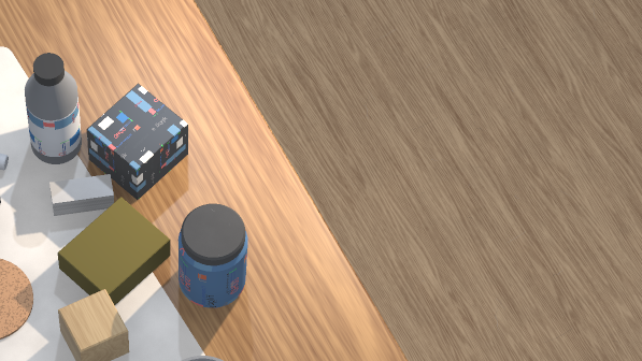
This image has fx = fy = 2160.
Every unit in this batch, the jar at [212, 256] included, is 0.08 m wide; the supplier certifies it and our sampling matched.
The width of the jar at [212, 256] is 0.08 m.
